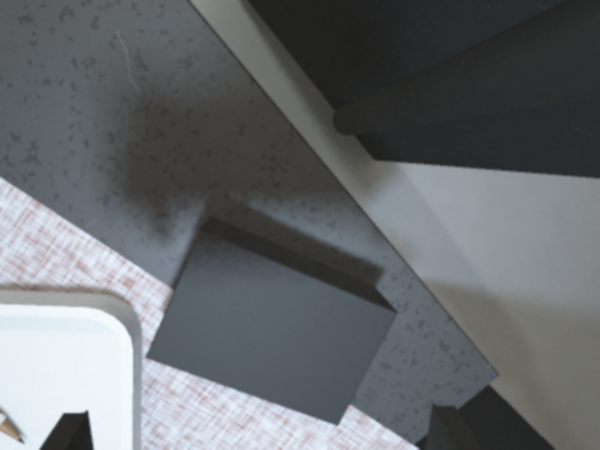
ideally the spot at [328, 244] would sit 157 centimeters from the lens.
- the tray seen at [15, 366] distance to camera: 24.5 centimeters.
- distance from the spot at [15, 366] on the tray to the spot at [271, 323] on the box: 17.6 centimeters.
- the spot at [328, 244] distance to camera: 25.8 centimeters.
